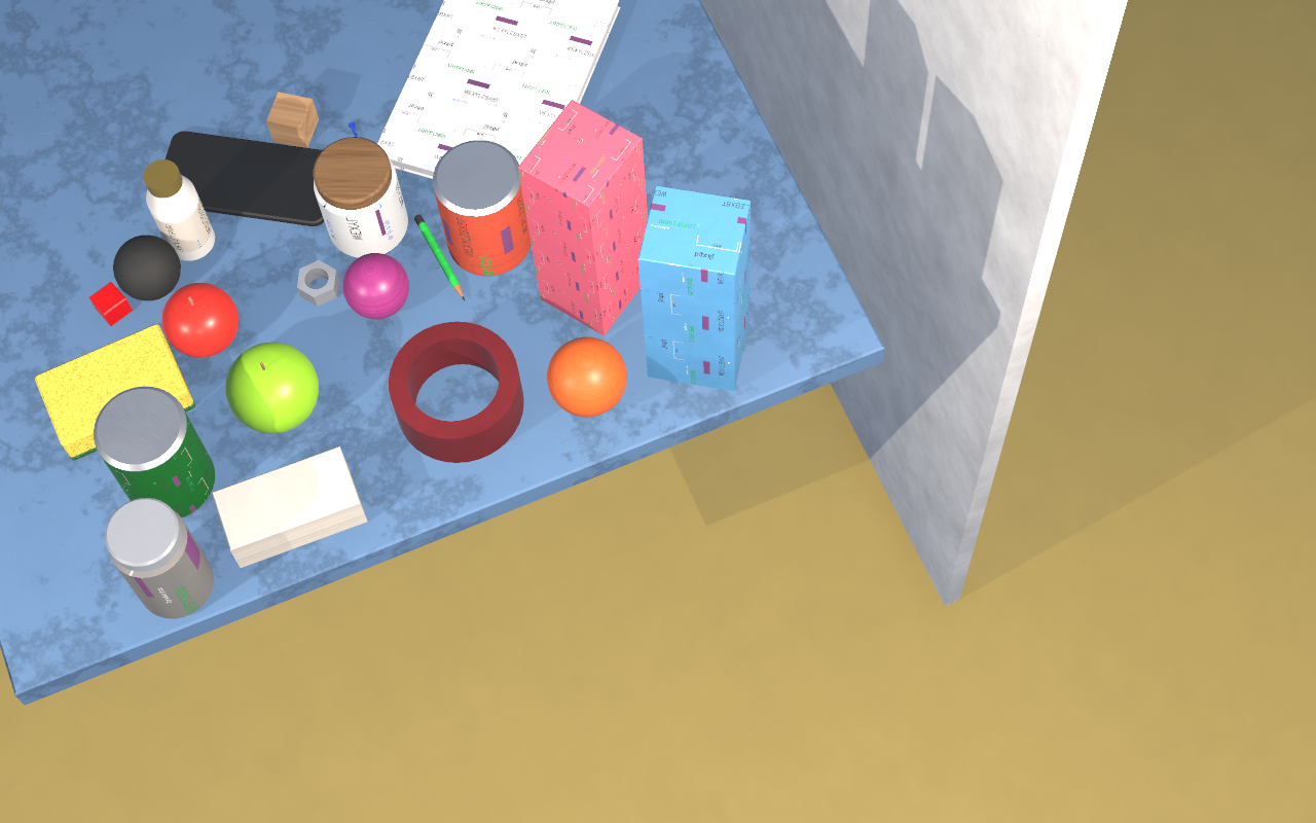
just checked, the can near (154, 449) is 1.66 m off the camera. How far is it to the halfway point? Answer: 0.83 m
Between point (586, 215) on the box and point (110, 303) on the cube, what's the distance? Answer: 0.46 m
